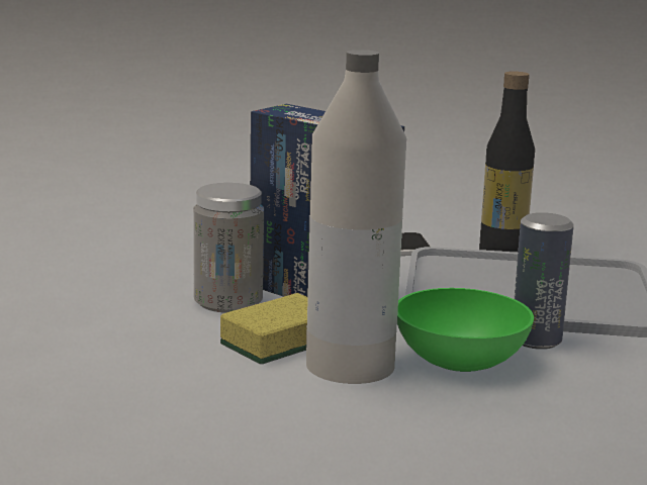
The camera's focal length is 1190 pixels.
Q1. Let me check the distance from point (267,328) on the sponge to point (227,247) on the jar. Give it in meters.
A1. 0.134 m.

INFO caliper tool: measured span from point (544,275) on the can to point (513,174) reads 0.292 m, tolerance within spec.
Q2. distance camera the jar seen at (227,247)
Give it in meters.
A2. 1.272 m.

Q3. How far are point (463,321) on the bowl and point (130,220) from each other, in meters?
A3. 0.563 m.

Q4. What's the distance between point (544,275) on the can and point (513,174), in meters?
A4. 0.292 m.

